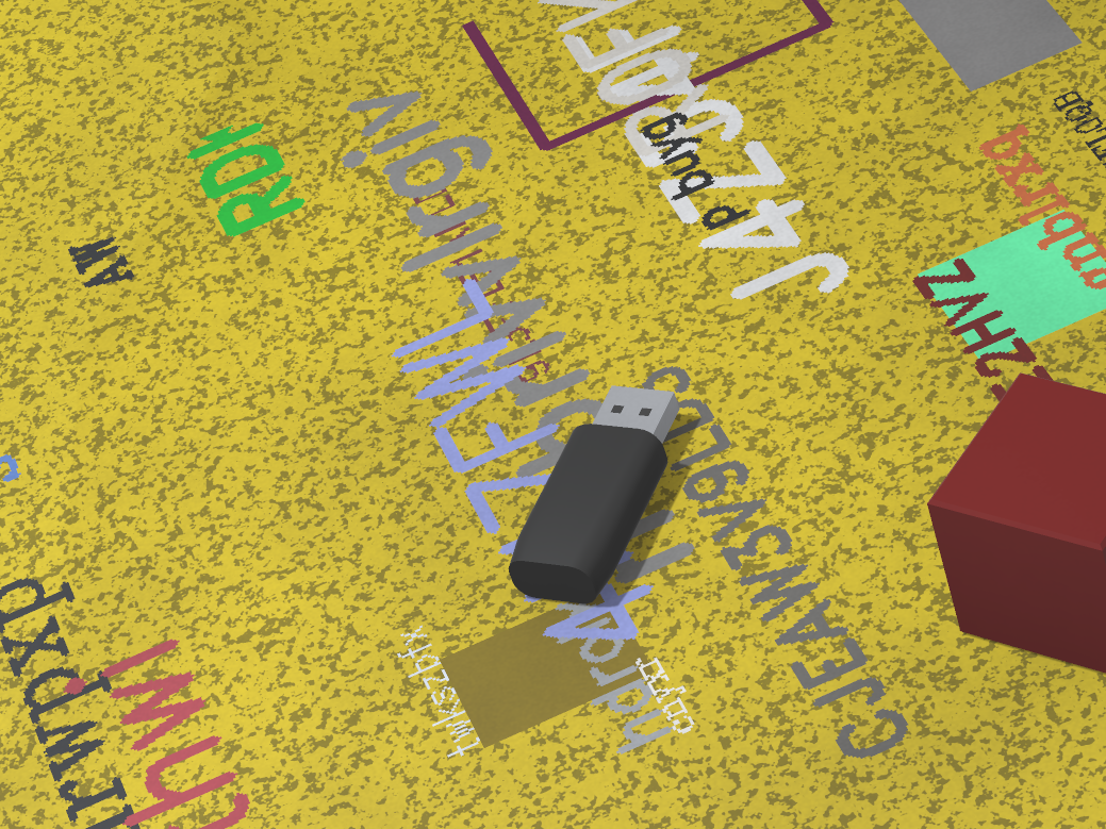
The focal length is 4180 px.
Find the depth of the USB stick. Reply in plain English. It's 70.3 centimeters away.
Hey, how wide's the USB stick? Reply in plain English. Somewhere near 1.7 centimeters.
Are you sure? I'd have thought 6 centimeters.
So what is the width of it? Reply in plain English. Around 1.7 centimeters across.
